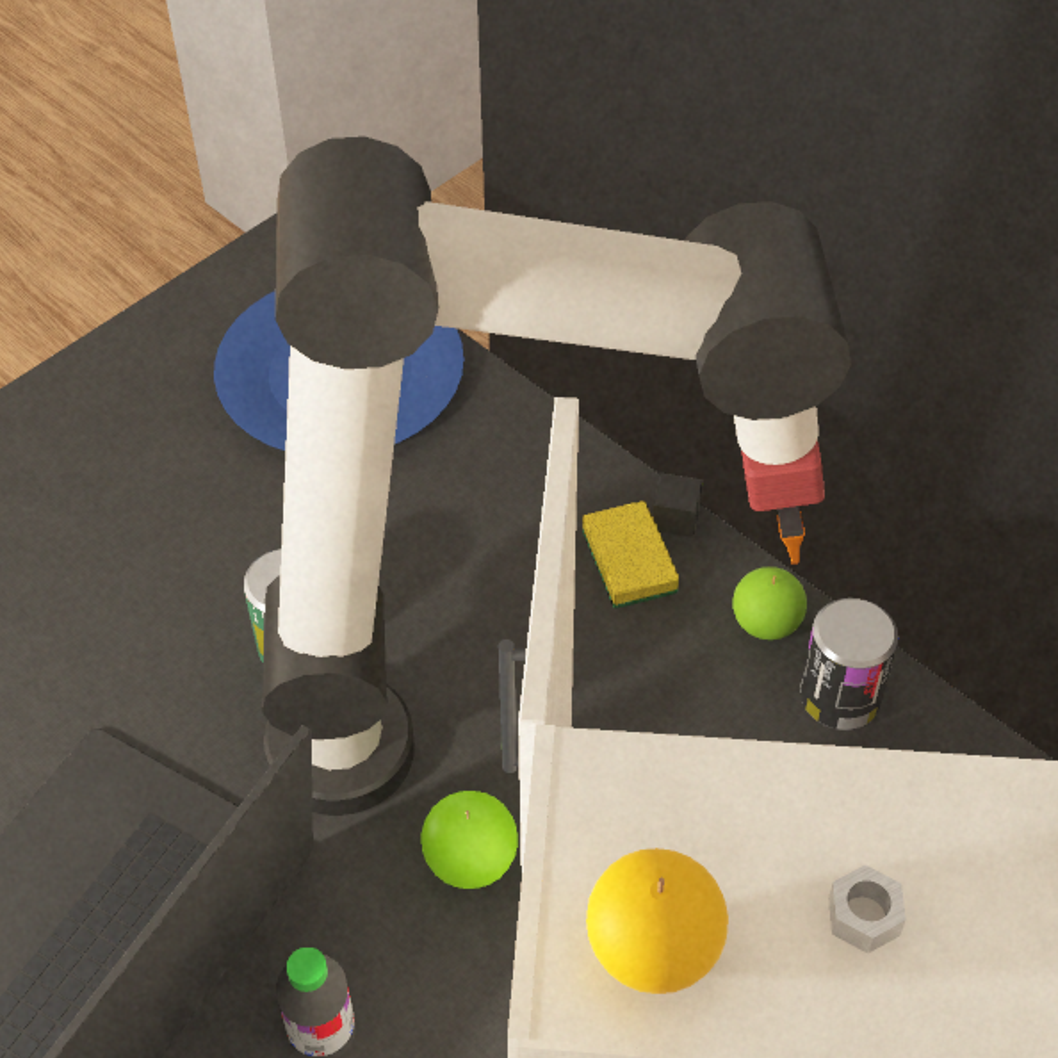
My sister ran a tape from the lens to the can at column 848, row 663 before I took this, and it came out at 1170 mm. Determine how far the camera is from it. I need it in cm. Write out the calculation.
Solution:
Depth = 117.0 cm (your figure)
There's nothing to calculate: the depth is 117.0 cm.
